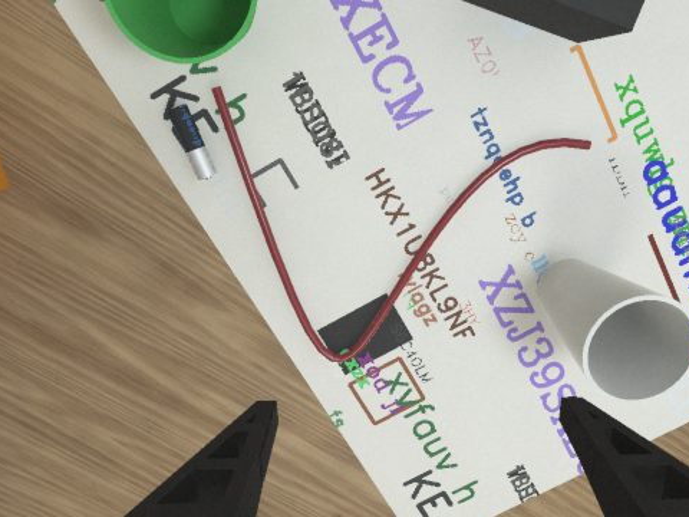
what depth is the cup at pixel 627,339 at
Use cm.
37.7 centimetres
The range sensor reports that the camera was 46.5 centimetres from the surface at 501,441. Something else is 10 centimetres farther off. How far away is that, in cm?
56.5 centimetres
